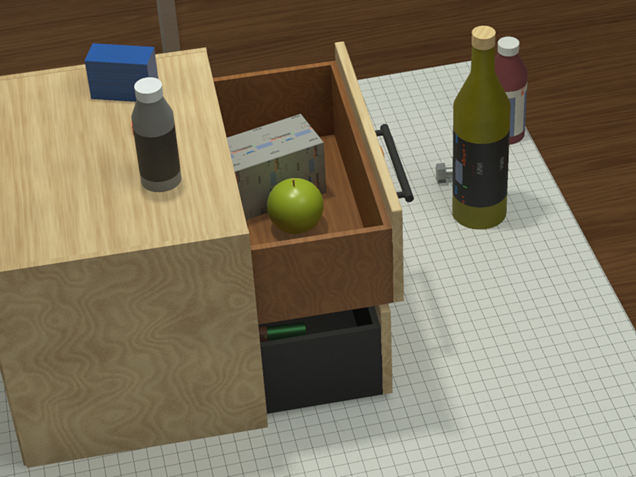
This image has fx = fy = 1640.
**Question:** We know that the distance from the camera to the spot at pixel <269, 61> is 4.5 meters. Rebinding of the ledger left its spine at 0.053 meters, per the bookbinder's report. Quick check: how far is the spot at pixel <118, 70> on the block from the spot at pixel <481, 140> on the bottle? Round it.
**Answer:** 0.5 meters.

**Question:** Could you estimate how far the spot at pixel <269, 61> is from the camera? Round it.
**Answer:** 4.5 meters.

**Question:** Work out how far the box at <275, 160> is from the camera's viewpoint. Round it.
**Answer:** 2.2 meters.

